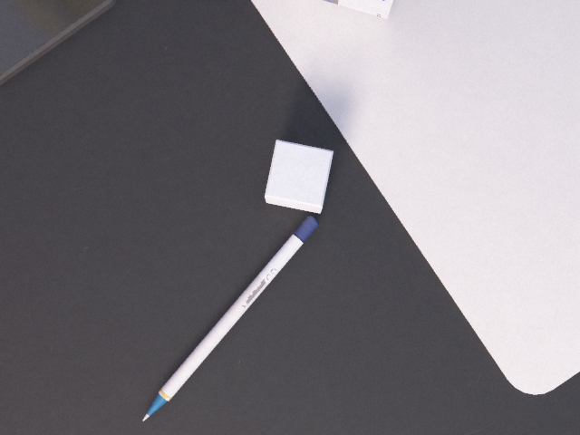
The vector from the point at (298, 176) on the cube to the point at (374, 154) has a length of 5 cm.
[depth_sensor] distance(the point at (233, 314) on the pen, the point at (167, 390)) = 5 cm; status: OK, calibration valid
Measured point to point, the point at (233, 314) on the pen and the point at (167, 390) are 5 cm apart.
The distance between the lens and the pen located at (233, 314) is 39.8 cm.
